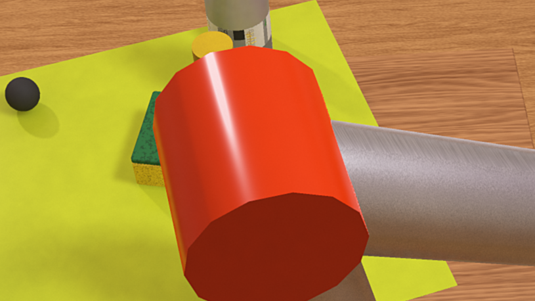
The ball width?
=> Somewhere near 0.03 m.
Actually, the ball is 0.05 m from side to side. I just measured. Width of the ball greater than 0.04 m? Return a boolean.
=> True
